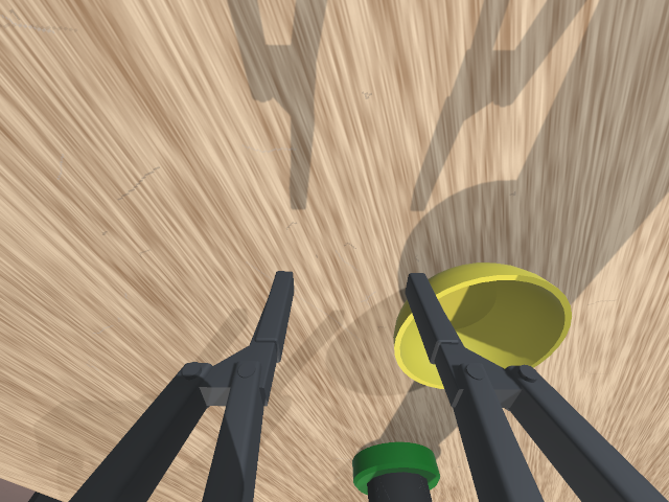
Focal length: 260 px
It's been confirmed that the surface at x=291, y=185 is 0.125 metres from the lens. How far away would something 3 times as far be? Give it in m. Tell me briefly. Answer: That would be 0.375 metres.
